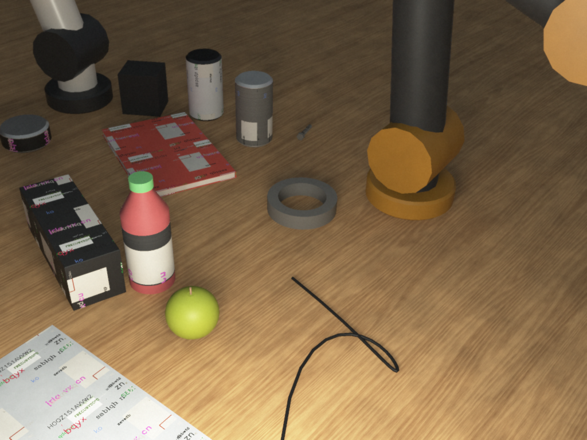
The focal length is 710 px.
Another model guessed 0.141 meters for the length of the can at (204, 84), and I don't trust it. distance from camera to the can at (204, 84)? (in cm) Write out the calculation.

Real size ≈ 13.4 cm
Opposite edges: (203, 48), (206, 121)
Size in pixels = √((206 − 203)² + (121 − 48)²) = 73 px
Depth = focal length × real size / size in pixels = 710 × 13.4 / 73 = 130.3 cm
